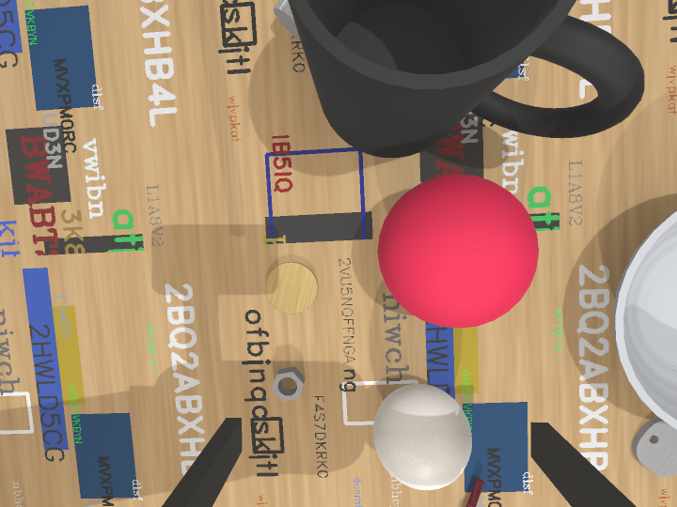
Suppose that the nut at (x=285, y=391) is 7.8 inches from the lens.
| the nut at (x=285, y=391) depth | 7.8 inches. |
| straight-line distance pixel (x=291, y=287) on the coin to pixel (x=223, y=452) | 3.2 inches. |
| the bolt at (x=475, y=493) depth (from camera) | 7.8 inches. |
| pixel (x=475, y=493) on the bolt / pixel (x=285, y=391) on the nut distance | 4.3 inches. |
